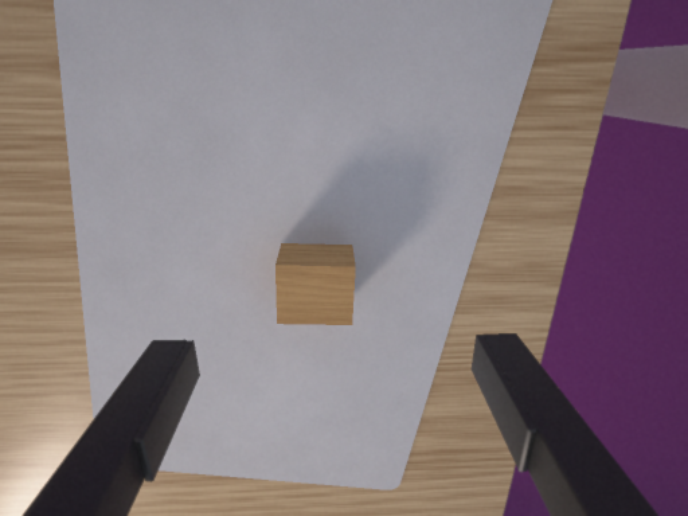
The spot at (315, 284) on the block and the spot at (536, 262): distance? 0.161 metres
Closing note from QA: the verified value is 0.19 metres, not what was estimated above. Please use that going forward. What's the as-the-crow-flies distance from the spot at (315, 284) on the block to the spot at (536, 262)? 0.19 metres
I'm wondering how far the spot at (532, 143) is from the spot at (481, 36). 0.085 metres
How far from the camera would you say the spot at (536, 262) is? 0.355 metres
